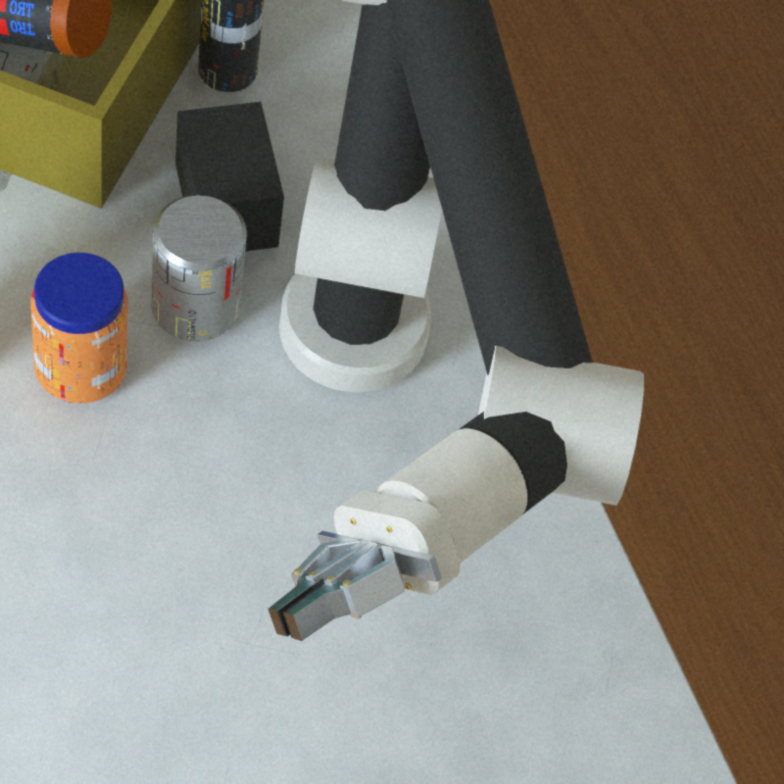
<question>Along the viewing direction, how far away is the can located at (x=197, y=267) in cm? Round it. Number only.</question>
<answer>176</answer>
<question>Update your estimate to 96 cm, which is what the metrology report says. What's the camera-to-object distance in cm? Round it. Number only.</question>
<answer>96</answer>
